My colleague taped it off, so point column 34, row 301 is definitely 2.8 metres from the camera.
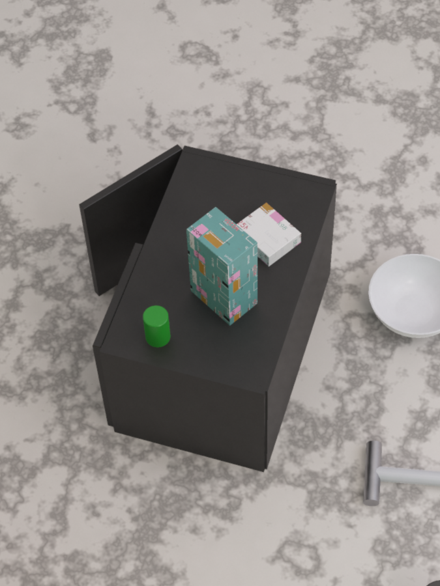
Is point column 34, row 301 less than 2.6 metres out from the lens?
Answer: No
